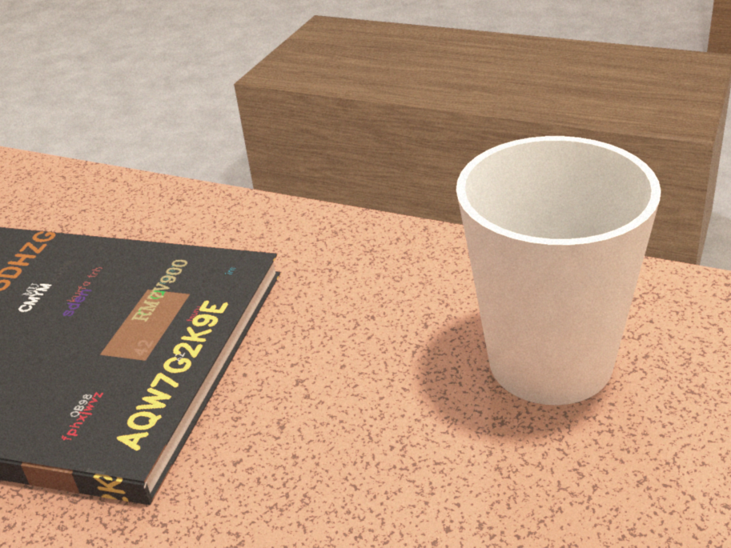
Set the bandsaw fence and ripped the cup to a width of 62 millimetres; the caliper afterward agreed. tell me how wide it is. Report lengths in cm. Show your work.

Physical span = 6.2 cm, as given
So the width is 6.2 cm.
